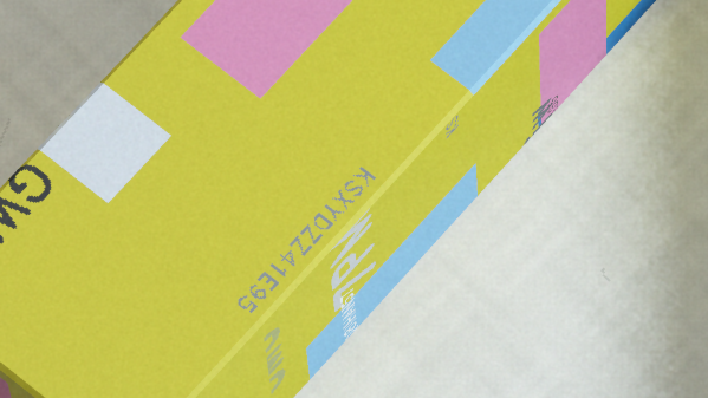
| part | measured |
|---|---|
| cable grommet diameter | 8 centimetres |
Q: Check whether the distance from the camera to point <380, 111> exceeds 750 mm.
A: yes
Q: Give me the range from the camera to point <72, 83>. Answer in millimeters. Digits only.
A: 940
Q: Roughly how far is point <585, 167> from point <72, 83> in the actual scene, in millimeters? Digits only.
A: 83
